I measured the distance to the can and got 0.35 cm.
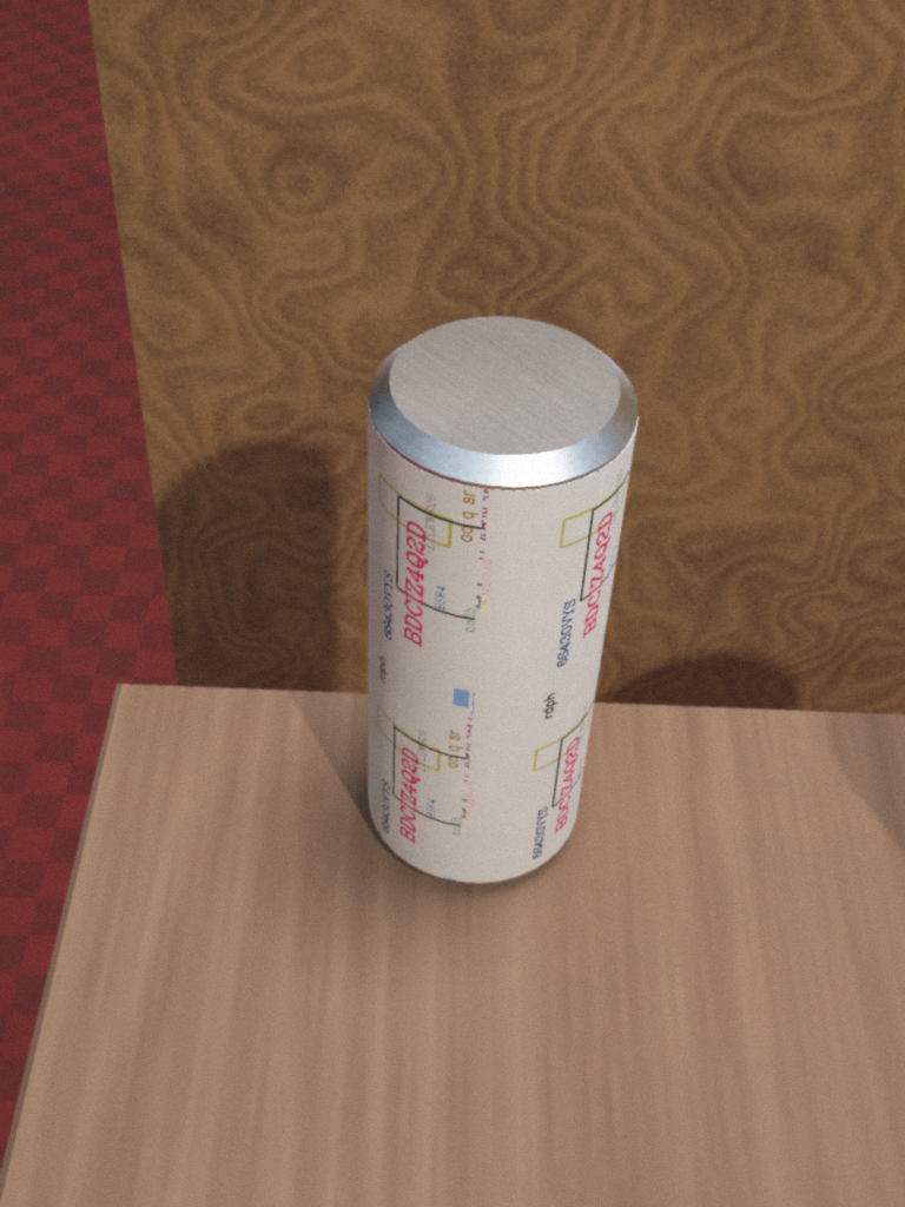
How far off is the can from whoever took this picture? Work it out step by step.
0.35 cm can't be right, so I'll go by the picture.
Actual span ≈ 5.1 cm
Opposite edges: (368, 582), (606, 618)
Apparent span = √((606 − 368)² + (618 − 582)²) = 241 px
Focal length ≈ 1520 px
Distance from the camera = focal length × actual span ÷ apparent span = 1520 × 5.1 ÷ 241 = 32.2 cm
